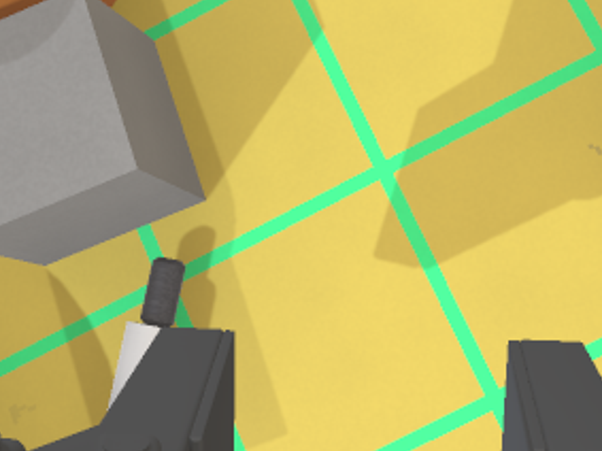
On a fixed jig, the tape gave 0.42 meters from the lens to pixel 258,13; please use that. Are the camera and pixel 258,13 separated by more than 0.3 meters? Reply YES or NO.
YES

